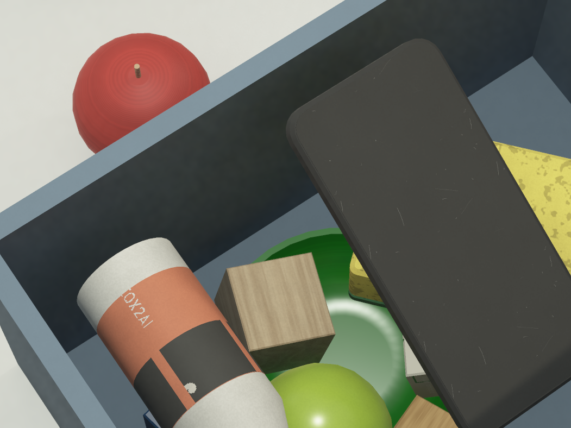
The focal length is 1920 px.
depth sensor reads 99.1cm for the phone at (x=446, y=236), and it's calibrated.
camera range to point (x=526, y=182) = 105cm
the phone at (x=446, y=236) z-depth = 99.1cm
